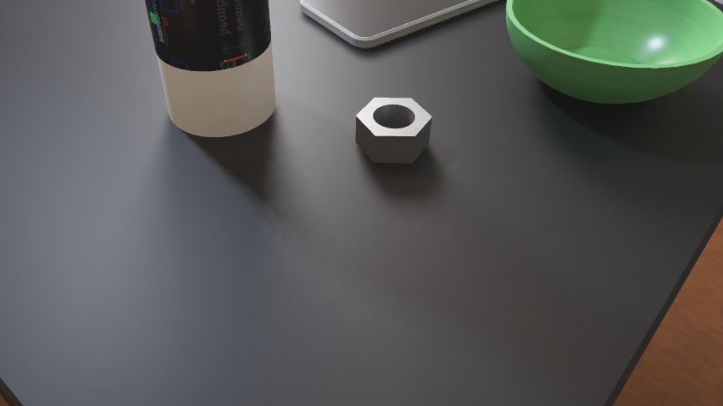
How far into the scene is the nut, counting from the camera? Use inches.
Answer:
11.7 in or so.
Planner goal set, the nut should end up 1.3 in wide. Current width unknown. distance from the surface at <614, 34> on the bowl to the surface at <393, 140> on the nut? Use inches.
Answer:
roughly 6.9 in
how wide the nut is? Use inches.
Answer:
roughly 1.4 in
